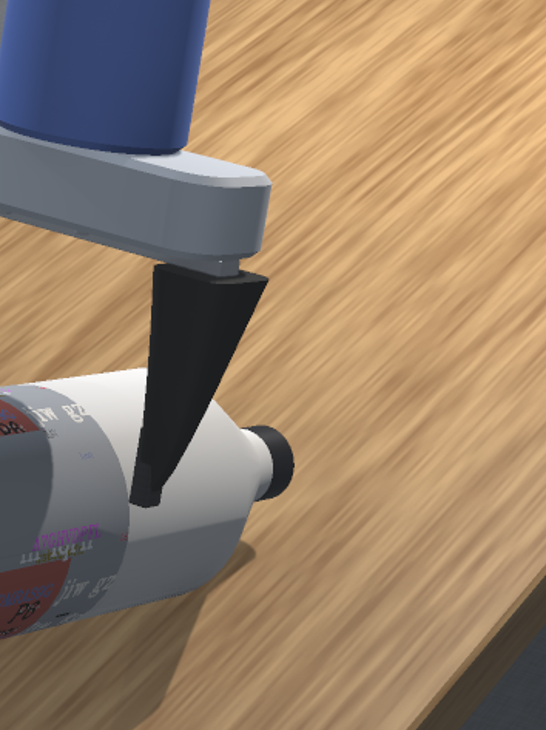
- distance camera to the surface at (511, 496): 1291 millimeters
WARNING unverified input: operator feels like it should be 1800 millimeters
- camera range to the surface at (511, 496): 1291 millimeters
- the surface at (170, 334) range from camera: 1070 millimeters
